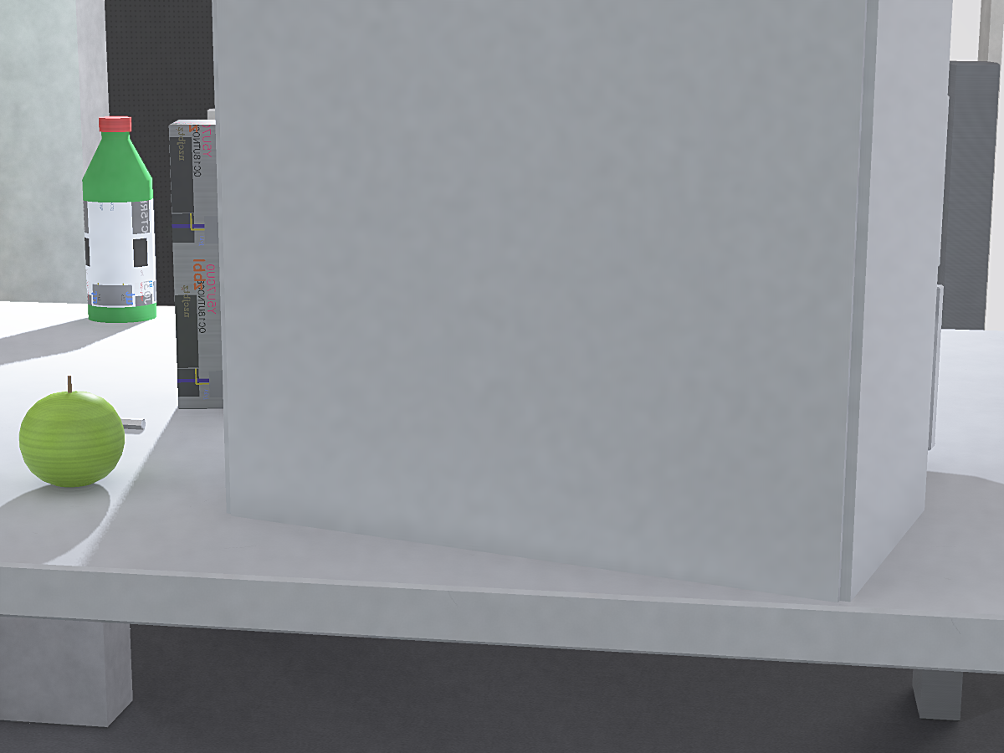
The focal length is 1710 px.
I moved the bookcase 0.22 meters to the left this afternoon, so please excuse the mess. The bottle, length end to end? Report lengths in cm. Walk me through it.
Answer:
Depth ~ 161.2 cm
Endpoints: (114, 116), (122, 322)
Size in the image = sqrt((122 - 114)**2 + (322 - 116)**2) = 206 px
Real size = depth * size in the image / focal length = 161.2 * 206 / 1710 = 19.4 cm
